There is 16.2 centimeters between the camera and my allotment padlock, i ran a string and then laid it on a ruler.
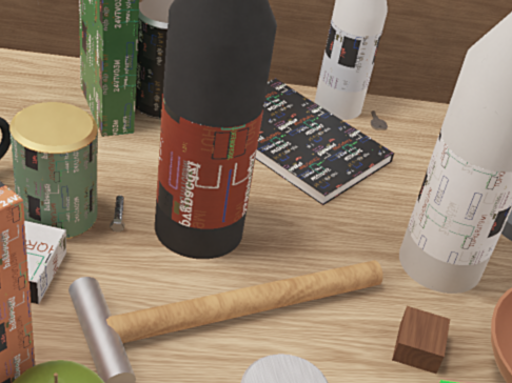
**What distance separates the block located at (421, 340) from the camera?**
~74.4 centimeters.

